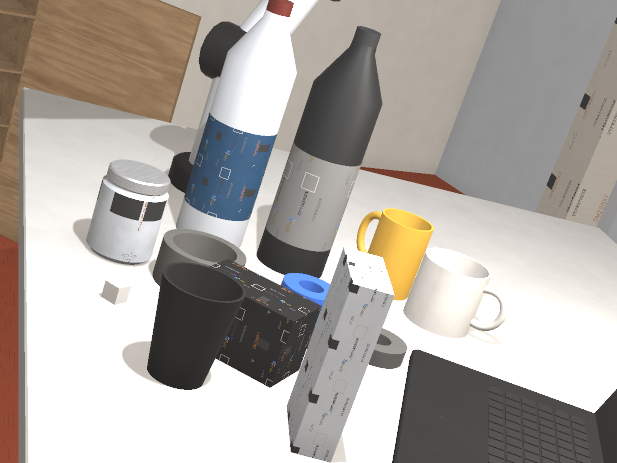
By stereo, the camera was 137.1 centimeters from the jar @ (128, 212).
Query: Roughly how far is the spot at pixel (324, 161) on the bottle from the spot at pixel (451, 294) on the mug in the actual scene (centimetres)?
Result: 22.1 centimeters
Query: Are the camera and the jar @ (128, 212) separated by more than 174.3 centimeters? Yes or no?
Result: No
